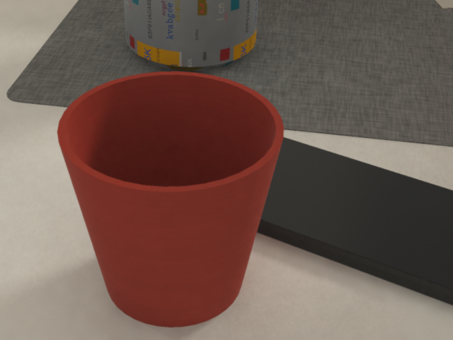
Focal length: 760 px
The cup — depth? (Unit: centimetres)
It's roughly 27 cm from the lens.
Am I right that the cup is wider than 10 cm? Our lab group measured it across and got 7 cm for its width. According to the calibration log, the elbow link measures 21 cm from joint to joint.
No
